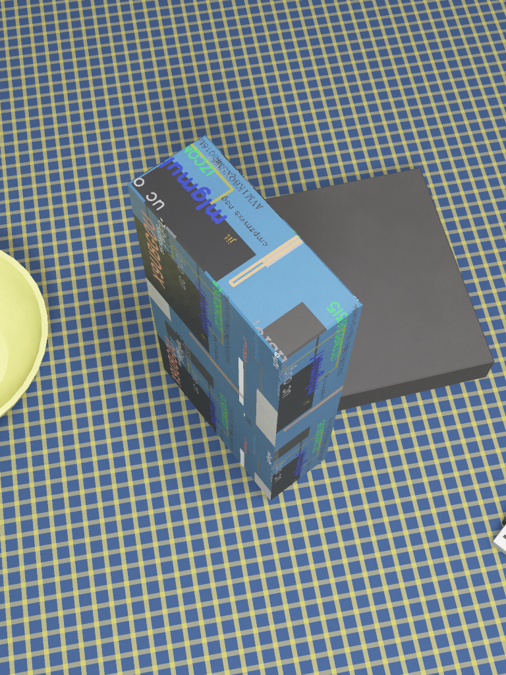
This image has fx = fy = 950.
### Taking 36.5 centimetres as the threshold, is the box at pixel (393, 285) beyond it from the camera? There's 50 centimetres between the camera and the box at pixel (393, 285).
yes

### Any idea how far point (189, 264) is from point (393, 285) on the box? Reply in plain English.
18.6 centimetres

